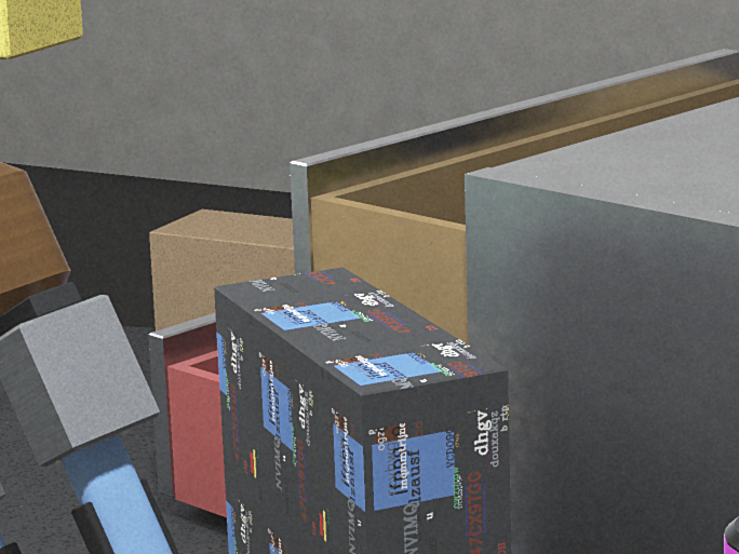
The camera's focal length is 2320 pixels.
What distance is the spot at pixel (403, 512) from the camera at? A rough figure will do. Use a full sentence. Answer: The spot at pixel (403, 512) has a depth from the camera of 0.88 metres.
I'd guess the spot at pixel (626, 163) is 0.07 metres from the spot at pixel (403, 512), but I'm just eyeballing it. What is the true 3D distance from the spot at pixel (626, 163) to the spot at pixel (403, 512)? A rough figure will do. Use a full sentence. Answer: The vector from the spot at pixel (626, 163) to the spot at pixel (403, 512) has a length of 0.25 metres.
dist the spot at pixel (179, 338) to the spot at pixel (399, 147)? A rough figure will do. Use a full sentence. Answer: The 3D distance between the spot at pixel (179, 338) and the spot at pixel (399, 147) comes to 0.17 metres.
